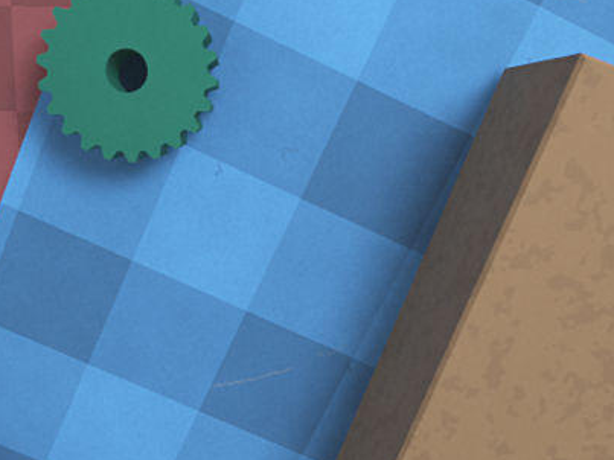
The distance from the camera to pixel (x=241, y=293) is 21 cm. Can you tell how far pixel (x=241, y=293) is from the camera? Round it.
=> 21 cm.
